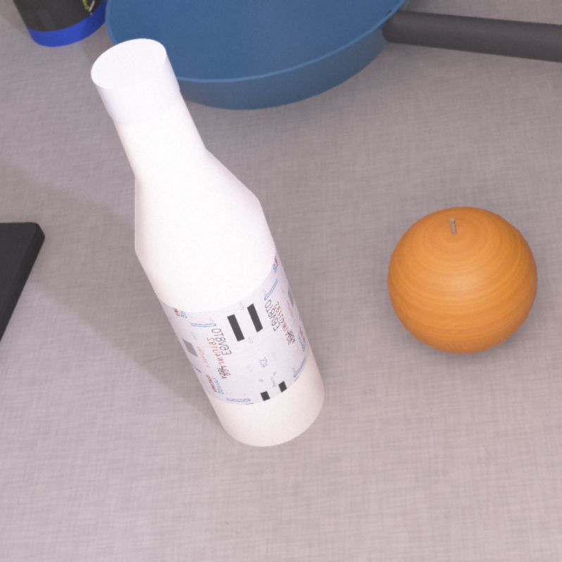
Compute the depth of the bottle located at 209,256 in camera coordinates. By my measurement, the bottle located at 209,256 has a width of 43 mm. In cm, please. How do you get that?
True span = 4.3 cm (given)
Endpoints: (144, 271), (263, 213)
Apparent span = √((263 - 144)² + (271 - 213)²) = 132 px
Focal length ≈ 1040 px
Distance = focal length × true span / apparent span = 1040 × 4.3 / 132 = 33.9 cm
